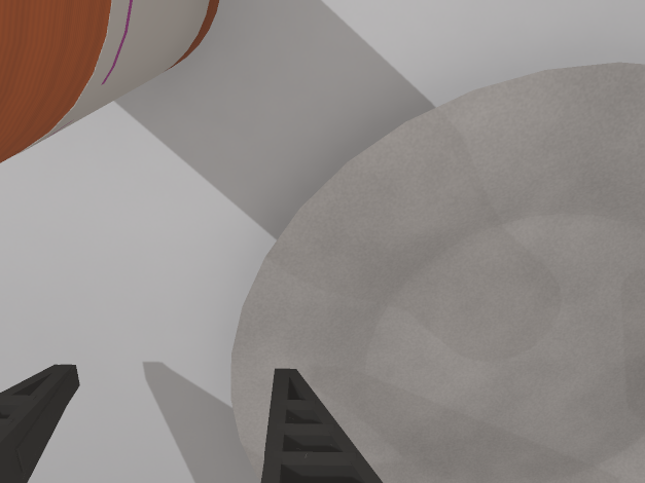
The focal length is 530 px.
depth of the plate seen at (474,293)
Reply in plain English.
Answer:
About 15 cm from the camera.
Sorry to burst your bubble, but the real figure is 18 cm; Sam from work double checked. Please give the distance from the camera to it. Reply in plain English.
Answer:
It's 18 cm away.
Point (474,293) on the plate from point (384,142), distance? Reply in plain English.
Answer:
Straight line: 6.7 cm.
